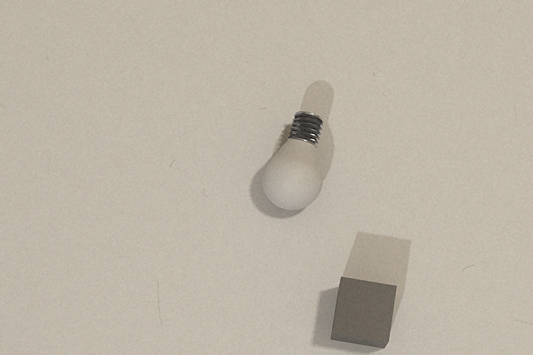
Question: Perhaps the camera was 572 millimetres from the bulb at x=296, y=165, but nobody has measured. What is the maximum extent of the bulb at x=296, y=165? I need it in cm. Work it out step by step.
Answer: Distance from the camera ≈ 61.3 cm
Edge pixels: (292, 209), (293, 123)
Apparent size = √((293 − 292)² + (209 − 123)²) = 86 px
Focal length ≈ 1140 px
Actual size = distance from the camera × apparent size / focal length = 61.3 × 86 / 1140 = 4.6 cm
